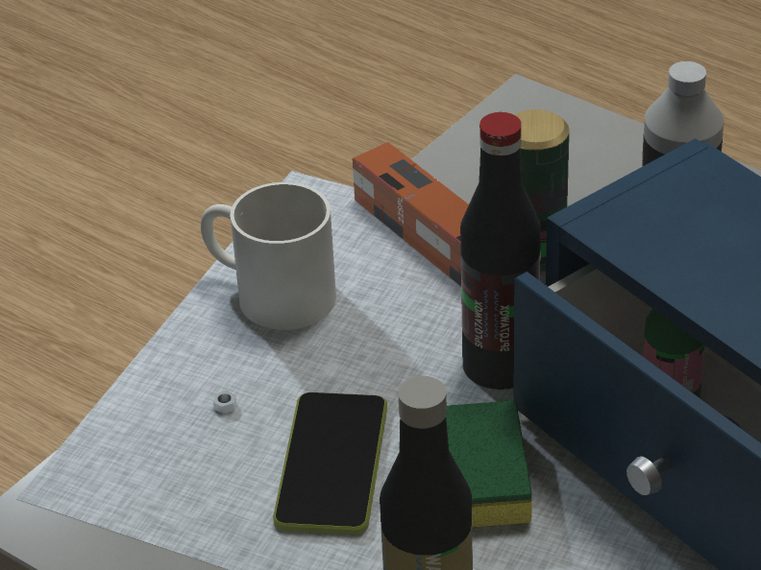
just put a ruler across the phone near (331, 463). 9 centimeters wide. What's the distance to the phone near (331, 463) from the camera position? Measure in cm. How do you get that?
Physical size = 9.0 cm (as stated)
Edge pixels: (285, 456), (376, 470)
Apparent size = √((376 − 285)² + (470 − 456)²) = 92 px
Focal length ≈ 2150 px
Distance = focal length × physical size / apparent size = 2150 × 9.0 / 92 = 210.3 cm
